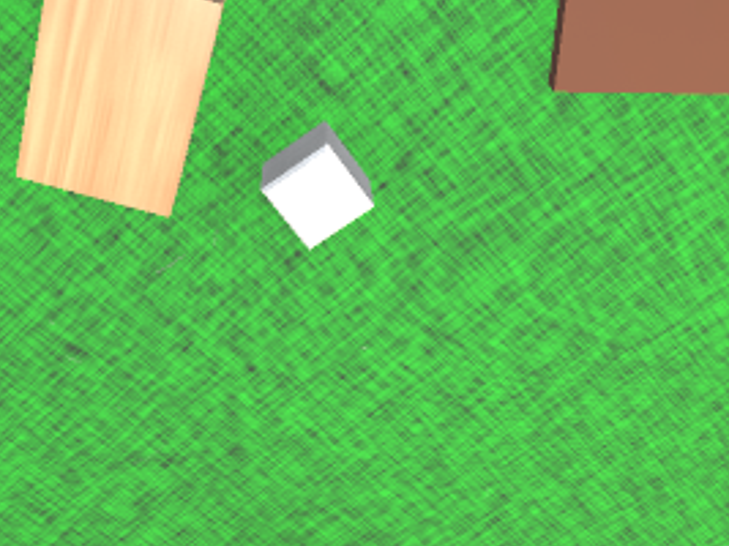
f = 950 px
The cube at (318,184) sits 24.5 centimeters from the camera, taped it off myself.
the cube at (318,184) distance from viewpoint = 24.5 centimeters.
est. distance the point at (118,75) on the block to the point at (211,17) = 2.6 centimeters.
